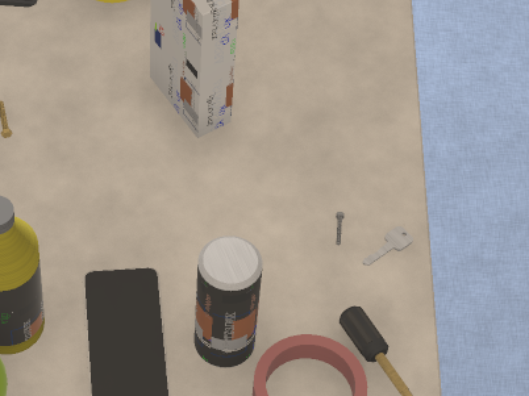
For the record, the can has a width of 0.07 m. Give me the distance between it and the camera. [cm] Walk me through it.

True span = 7.0 cm, as given
Edges: (196, 298), (258, 305)
Span in the image = √((258 - 196)² + (305 - 298)²) = 62 px
Focal length ≈ 1750 px
Depth = focal length × true span / span in the image = 1750 × 7.0 / 62 = 197.6 cm
